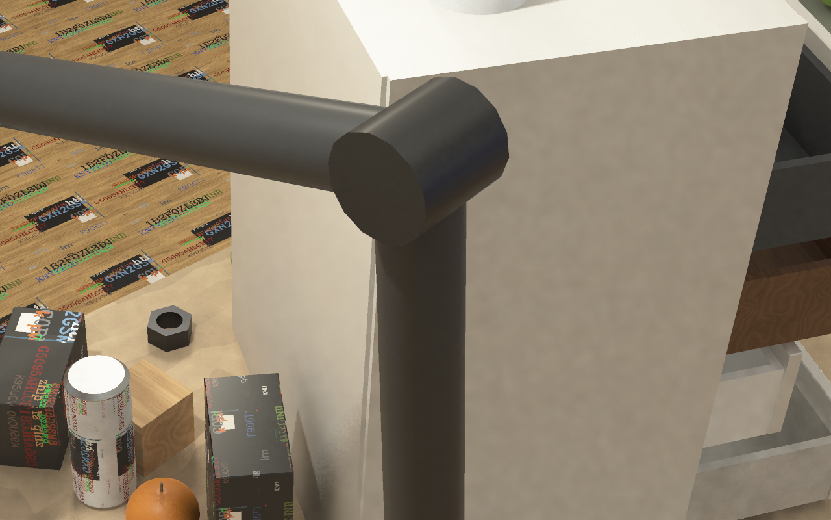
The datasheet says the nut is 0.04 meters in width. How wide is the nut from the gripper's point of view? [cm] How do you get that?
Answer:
True span = 4.0 cm, as given
No estimate is needed, so the answer is 4.0 cm.
